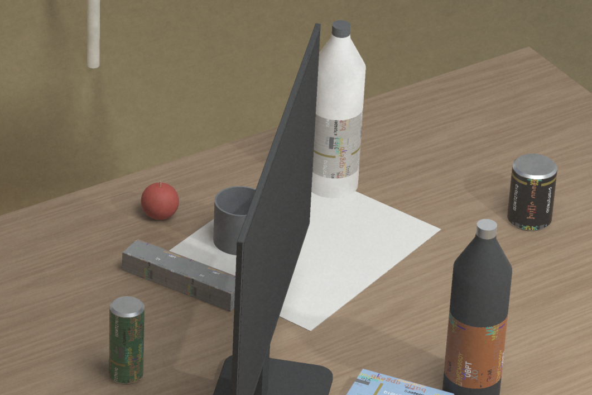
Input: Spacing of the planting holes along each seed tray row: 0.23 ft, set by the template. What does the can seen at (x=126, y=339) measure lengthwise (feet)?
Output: Approx. 0.5 ft
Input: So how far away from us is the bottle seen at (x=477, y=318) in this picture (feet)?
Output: Approx. 14.7 ft
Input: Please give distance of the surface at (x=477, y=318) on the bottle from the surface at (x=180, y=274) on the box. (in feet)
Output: Approx. 1.8 ft
